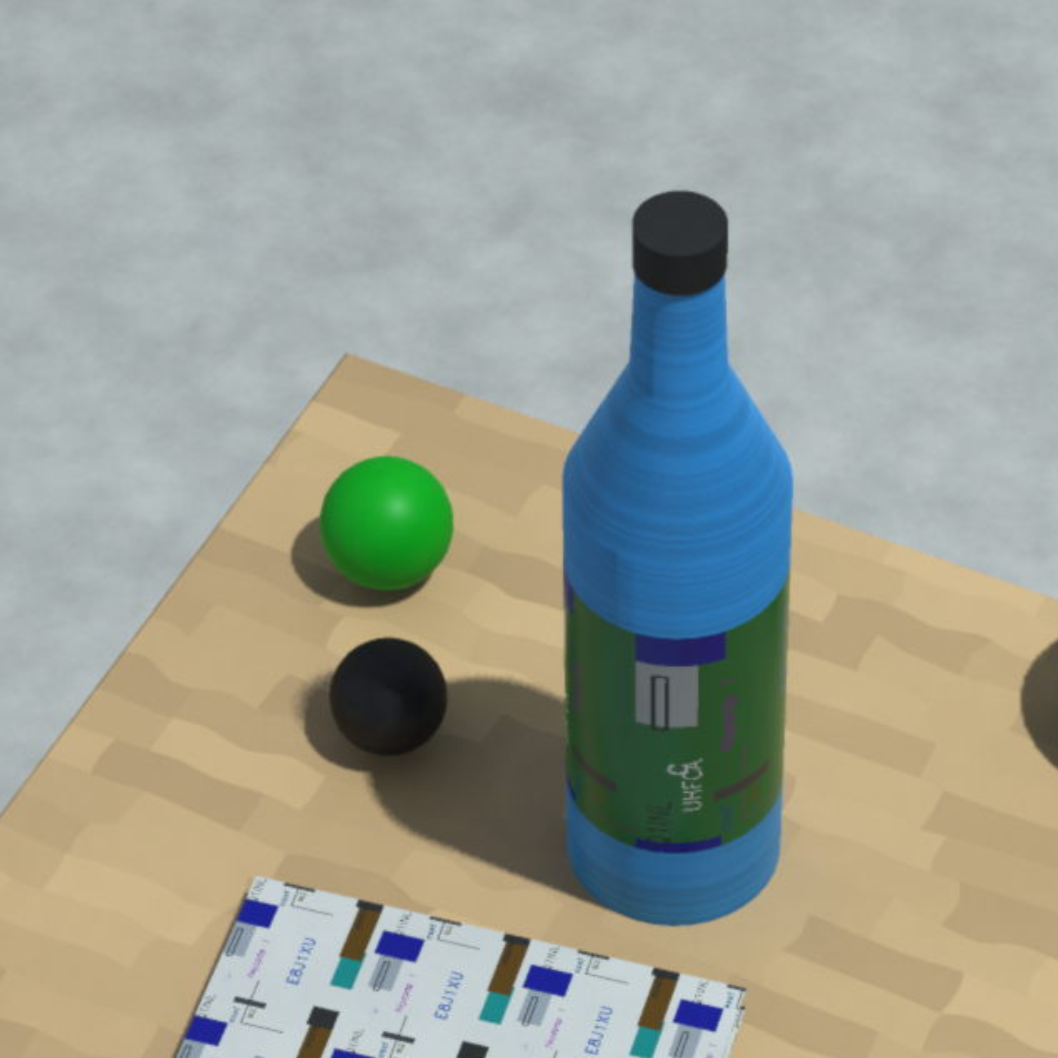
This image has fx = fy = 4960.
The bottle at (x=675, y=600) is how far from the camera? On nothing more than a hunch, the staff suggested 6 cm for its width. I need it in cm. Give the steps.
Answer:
True size ≈ 7.5 cm
Endpoints: (563, 558), (790, 558)
Size in the image = 790 − 563 = 227 px
Distance from the camera = focal length × true size / size in the image = 4960 × 7.5 / 227 = 163.9 cm
